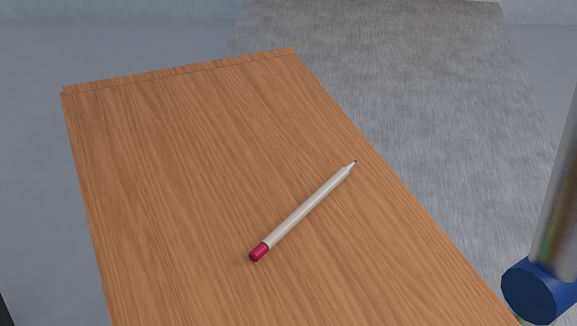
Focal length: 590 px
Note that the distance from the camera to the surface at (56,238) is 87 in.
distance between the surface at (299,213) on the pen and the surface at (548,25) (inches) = 149.7
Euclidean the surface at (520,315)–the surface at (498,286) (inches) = 8.6
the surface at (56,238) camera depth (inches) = 87
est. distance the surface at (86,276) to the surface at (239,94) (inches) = 70.4
